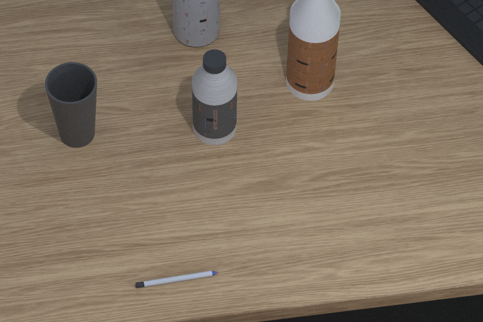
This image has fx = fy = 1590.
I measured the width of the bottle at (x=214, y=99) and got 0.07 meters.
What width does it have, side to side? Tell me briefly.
No need to estimate: it's 0.07 meters.
